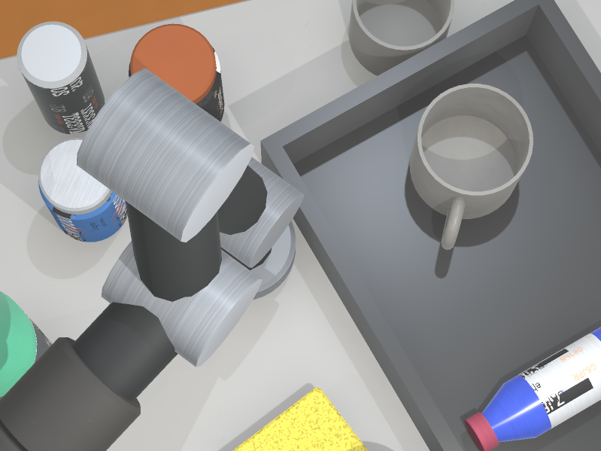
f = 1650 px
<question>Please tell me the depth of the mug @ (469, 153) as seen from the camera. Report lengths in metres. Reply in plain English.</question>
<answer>It's 1.36 m away.</answer>
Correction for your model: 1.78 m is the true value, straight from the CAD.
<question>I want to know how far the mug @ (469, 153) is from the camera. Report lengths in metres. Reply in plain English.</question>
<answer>The stated value is 1.78 m.</answer>
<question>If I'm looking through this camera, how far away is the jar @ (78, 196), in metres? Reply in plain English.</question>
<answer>The depth is 1.63 m.</answer>
